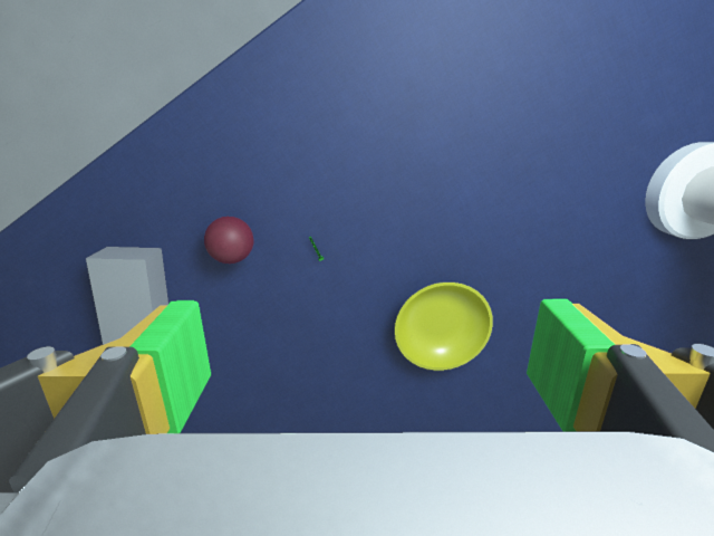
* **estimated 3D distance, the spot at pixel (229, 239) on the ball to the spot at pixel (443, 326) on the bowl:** 23.4 cm
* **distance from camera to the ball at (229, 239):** 33.7 cm
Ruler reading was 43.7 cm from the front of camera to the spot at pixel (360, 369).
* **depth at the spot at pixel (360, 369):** 43.7 cm
